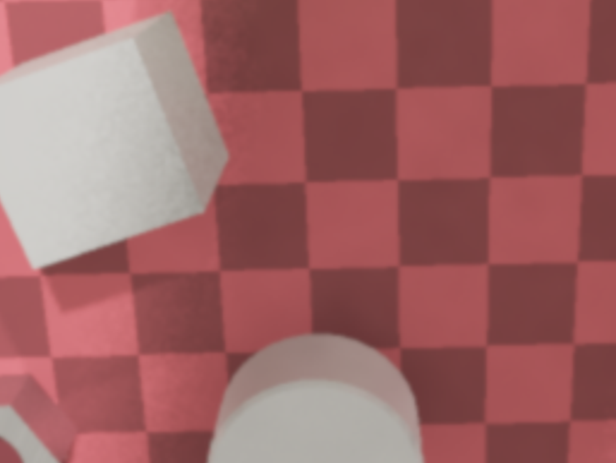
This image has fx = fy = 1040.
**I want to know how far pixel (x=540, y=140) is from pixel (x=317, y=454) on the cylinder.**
The 3D distance between pixel (x=317, y=454) on the cylinder and pixel (x=540, y=140) comes to 86 mm.

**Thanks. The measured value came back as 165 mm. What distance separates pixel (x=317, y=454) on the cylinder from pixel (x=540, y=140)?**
A straight line from pixel (x=317, y=454) on the cylinder to pixel (x=540, y=140) would be 165 mm long.

